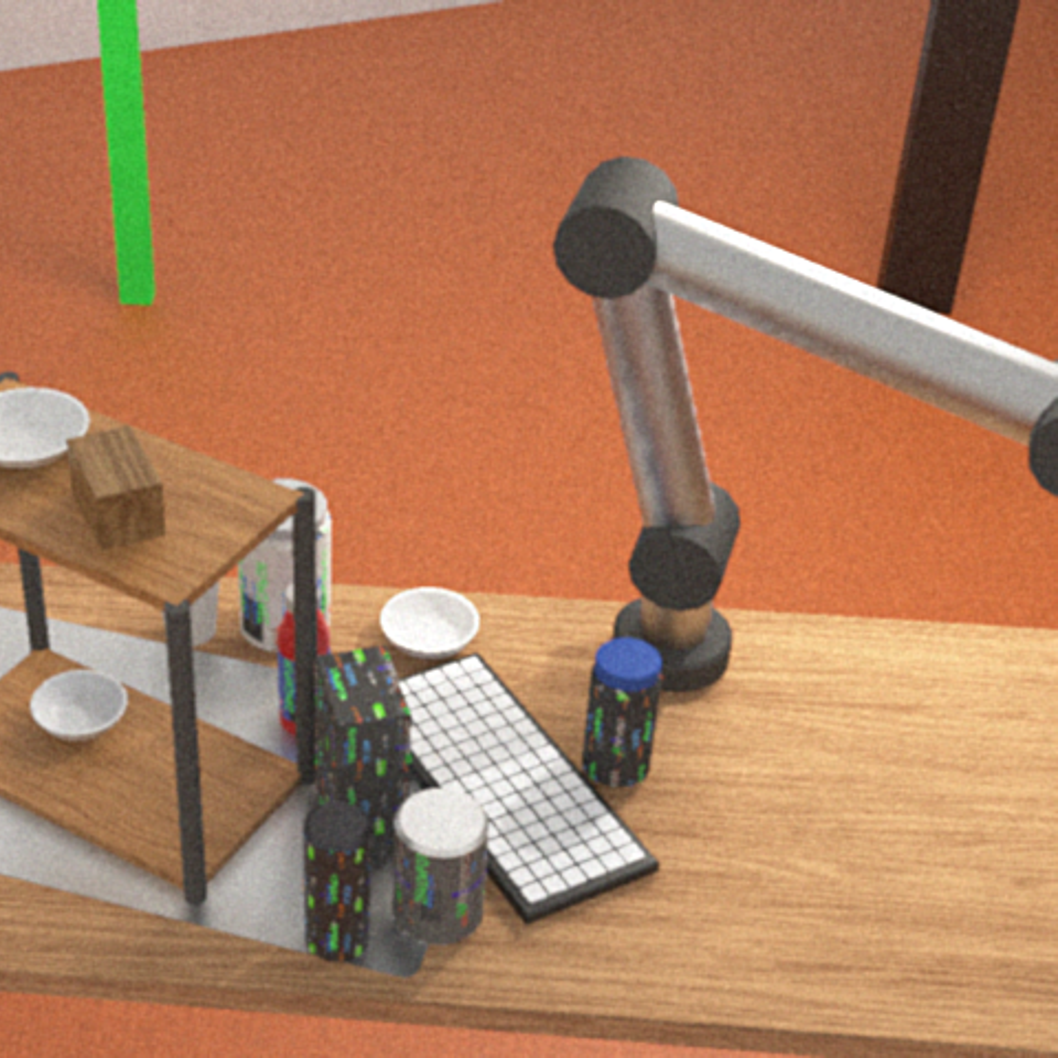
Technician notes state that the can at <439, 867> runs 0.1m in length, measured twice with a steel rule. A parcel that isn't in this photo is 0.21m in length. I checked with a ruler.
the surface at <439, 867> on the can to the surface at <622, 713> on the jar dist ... 0.19m
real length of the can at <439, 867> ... 0.1m
